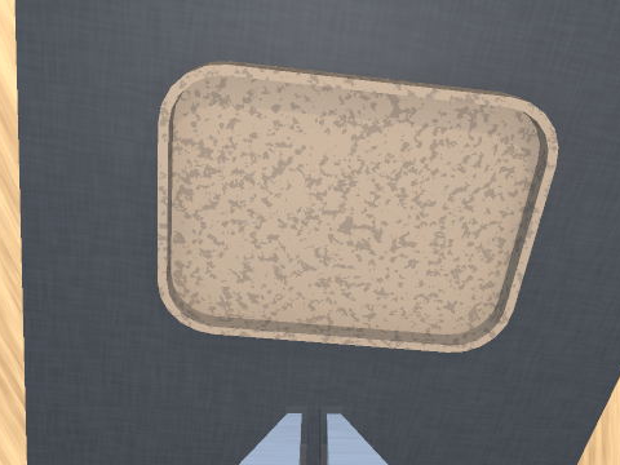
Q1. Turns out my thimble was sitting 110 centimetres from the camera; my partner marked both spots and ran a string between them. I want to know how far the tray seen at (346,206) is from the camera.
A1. about 25.1 centimetres

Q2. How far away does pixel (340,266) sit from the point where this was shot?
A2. about 26.3 centimetres

